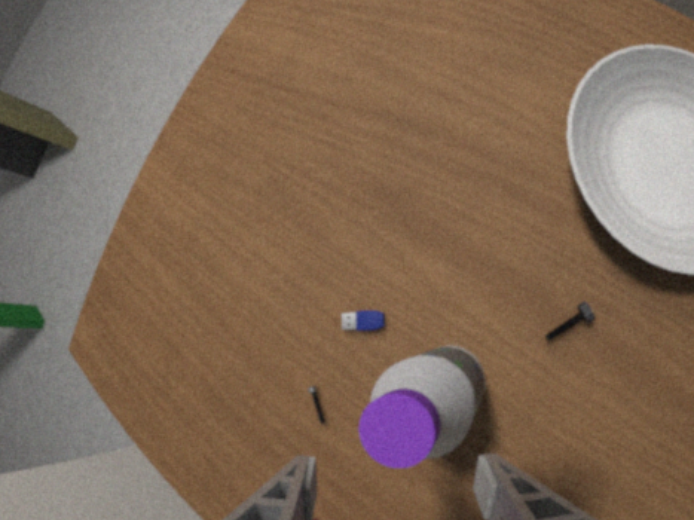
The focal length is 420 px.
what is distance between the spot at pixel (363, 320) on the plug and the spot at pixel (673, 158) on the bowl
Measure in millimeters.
Around 255 mm.
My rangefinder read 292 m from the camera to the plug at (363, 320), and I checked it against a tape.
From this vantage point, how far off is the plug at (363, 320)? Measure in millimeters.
292 m can't be right. It looks like about 292 mm.
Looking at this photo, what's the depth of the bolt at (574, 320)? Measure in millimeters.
That's 237 mm.
